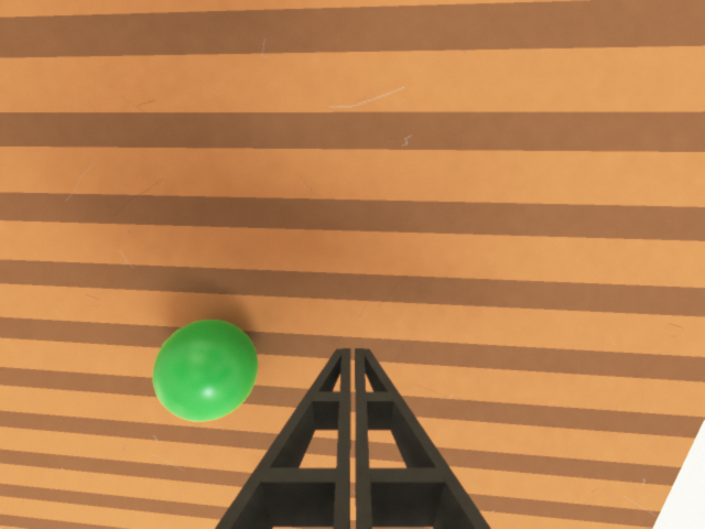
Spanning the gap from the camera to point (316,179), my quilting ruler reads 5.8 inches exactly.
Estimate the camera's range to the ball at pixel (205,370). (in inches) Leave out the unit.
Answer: 5.6
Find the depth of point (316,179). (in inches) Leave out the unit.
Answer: 5.8
